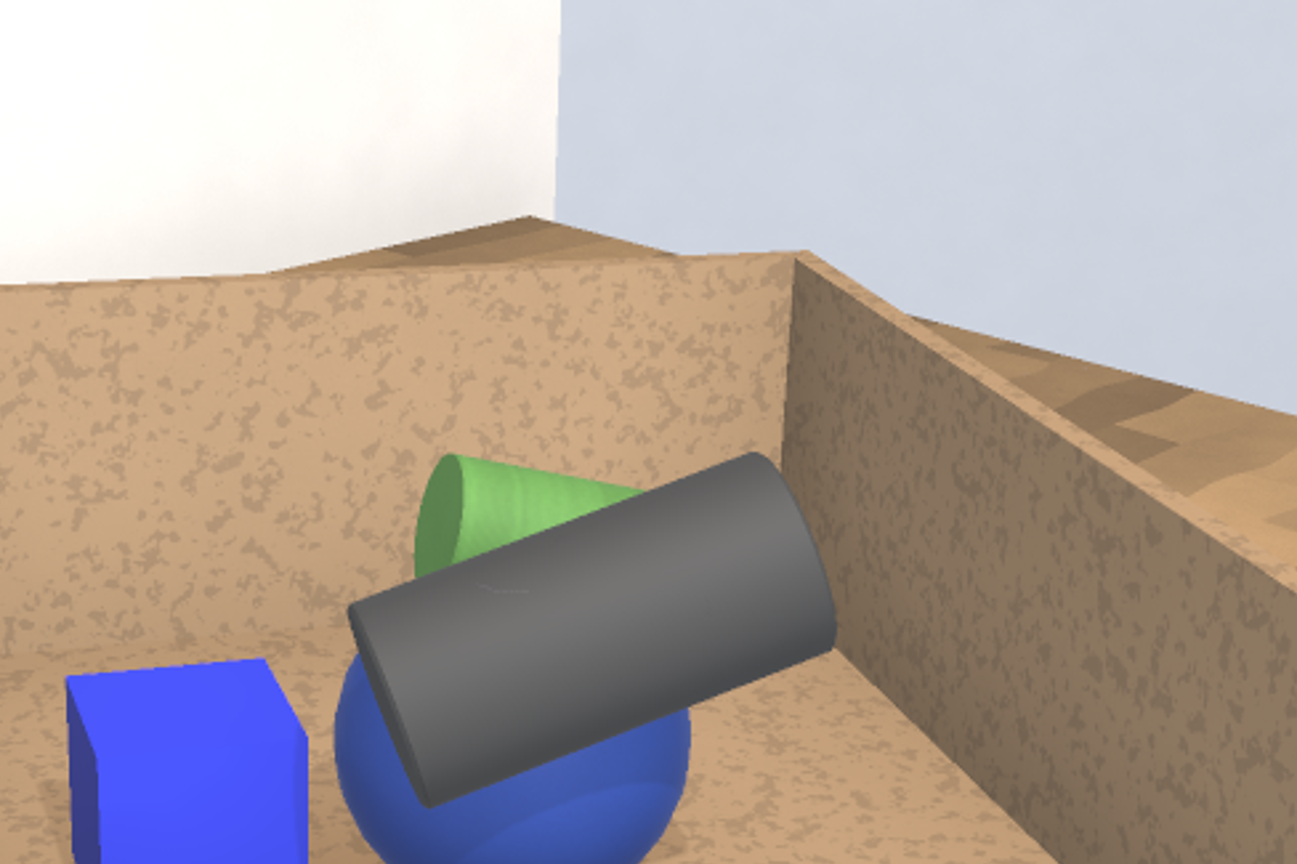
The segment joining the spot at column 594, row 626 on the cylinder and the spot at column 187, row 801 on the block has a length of 7.9 cm.
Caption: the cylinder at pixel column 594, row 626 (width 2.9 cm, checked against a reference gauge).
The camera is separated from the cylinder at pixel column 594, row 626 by 35.5 cm.
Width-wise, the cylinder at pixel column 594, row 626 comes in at 2.9 cm.
